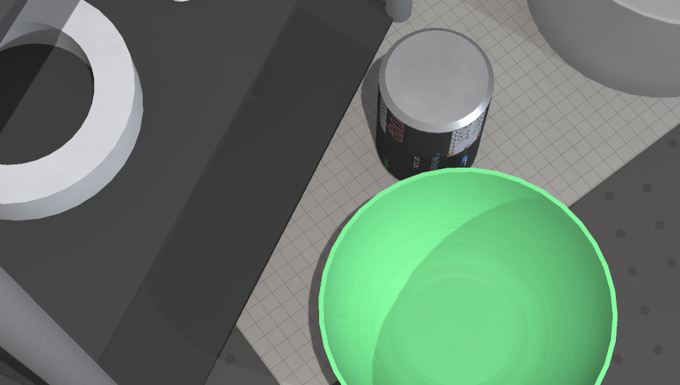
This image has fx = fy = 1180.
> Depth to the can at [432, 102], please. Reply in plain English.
It's about 74.3cm away.
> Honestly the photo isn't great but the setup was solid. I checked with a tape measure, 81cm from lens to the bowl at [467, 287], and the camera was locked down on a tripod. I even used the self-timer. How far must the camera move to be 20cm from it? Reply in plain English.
That would be 61cm.
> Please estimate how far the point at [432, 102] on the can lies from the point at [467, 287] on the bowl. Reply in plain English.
It comes to 14.3cm.
